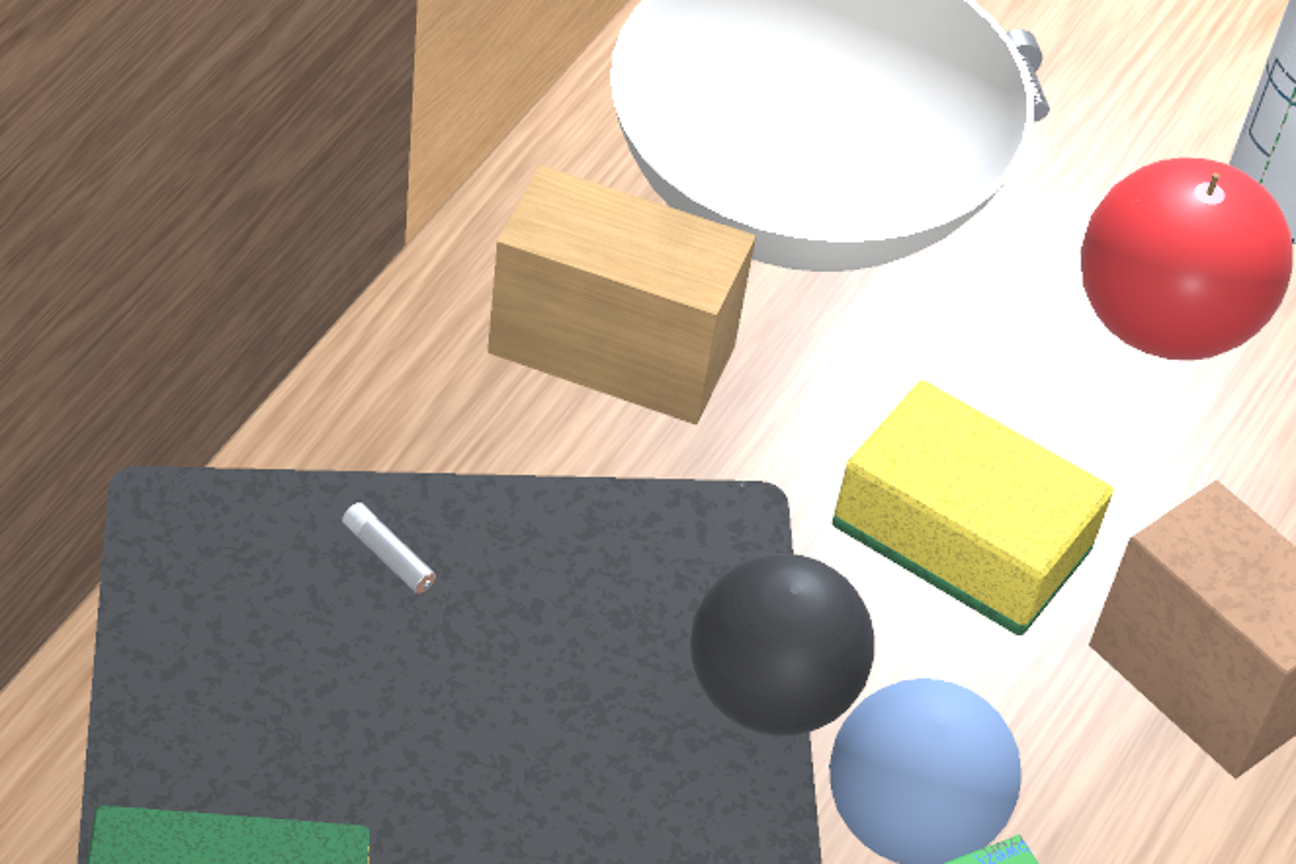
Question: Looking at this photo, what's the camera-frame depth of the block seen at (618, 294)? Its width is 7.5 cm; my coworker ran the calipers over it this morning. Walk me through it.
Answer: True size = 7.5 cm, as given
Edges: (497, 254), (736, 333)
Size in pixels = sqrt((736 - 497)^2 + (333 - 254)^2) = 252 px
Focal length ≈ 2930 px
Distance from the camera = focal length * true size / size in pixels = 2930 * 7.5 / 252 = 87.2 cm
